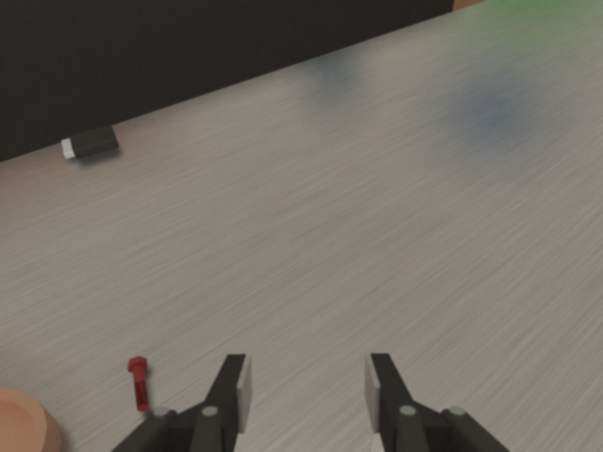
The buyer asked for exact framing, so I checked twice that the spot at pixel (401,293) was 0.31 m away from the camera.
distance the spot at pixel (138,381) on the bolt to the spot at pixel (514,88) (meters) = 0.559
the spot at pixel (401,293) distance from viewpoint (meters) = 0.31
